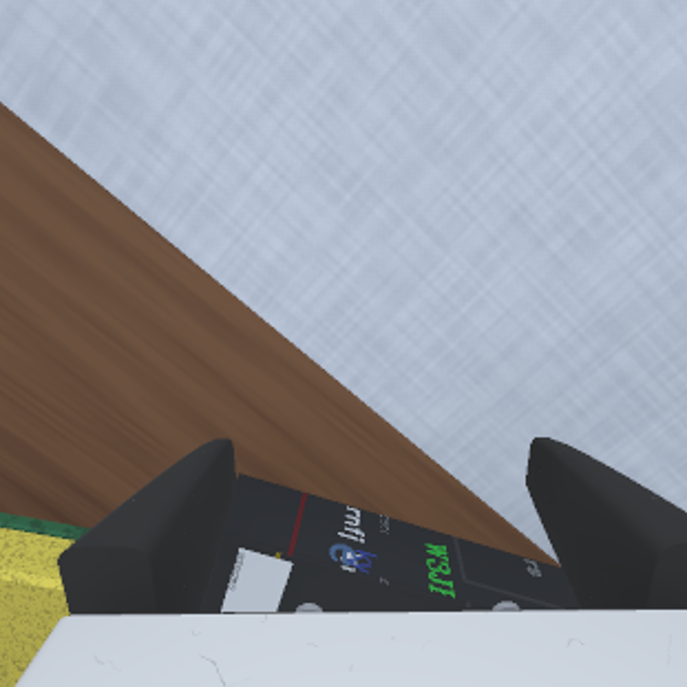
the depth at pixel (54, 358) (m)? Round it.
0.16 meters
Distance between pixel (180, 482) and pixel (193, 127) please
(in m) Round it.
0.1 meters
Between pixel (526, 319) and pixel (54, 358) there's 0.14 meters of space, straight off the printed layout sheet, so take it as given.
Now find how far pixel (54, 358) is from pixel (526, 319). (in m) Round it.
0.14 meters
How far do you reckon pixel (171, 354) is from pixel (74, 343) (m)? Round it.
0.03 meters
